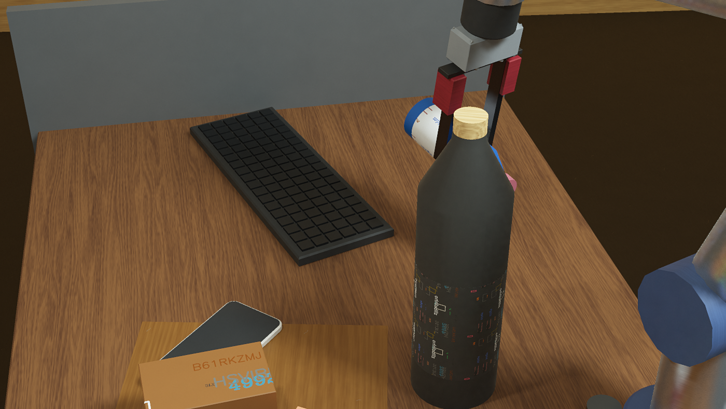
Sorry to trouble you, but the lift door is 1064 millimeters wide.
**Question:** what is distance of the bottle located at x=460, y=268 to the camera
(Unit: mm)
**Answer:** 940 millimeters

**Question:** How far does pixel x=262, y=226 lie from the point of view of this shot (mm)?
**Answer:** 1304 millimeters

